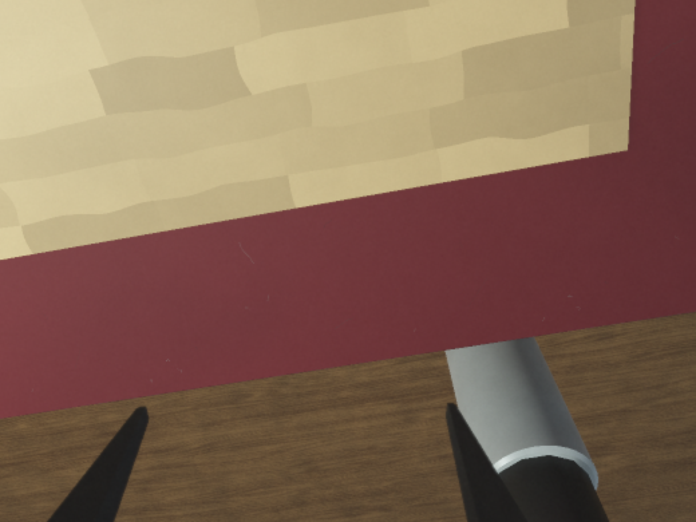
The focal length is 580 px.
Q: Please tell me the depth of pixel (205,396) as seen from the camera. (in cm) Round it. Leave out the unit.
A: 124
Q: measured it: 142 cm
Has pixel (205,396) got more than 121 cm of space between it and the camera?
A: Yes
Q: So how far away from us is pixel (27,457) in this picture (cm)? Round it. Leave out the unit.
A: 152
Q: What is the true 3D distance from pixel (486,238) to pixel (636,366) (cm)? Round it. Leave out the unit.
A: 116
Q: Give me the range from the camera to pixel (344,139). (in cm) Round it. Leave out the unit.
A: 38
